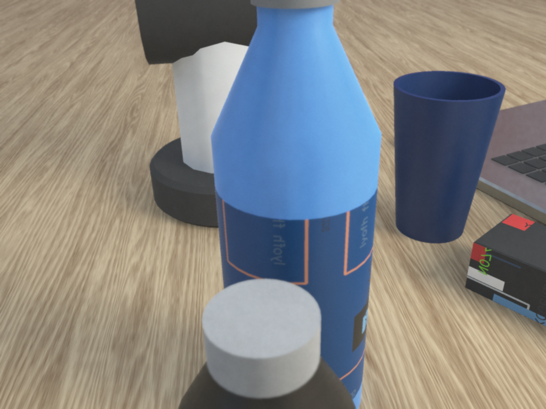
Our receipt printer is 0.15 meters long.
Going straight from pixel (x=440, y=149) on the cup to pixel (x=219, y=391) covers 0.253 meters.
